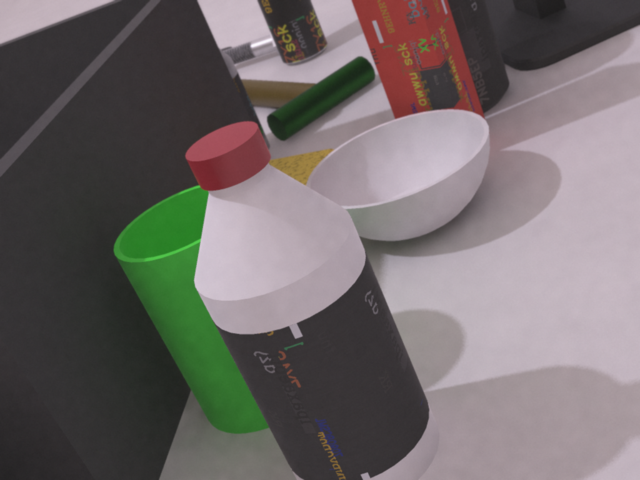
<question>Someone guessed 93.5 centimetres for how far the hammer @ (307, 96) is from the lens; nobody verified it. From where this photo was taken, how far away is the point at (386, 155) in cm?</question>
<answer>It's about 63.1 cm away.</answer>
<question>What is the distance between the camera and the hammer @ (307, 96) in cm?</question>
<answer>It's about 80.9 cm away.</answer>
